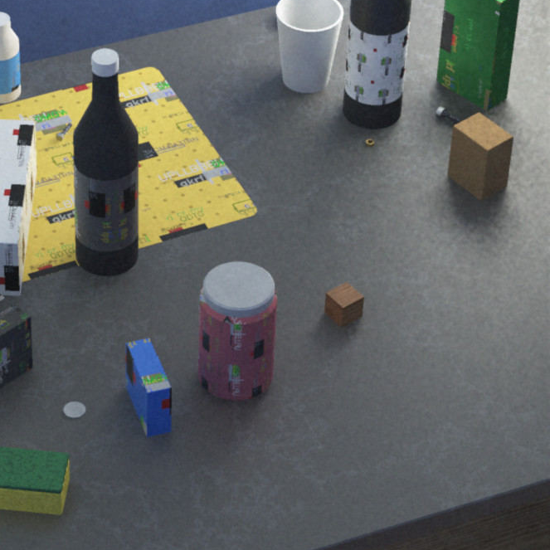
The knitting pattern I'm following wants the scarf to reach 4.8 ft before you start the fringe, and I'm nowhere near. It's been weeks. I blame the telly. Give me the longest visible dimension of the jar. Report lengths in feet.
0.5 ft.
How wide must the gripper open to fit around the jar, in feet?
0.3 ft.
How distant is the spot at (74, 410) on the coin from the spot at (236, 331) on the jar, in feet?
0.7 ft.
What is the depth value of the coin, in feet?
9.1 ft.
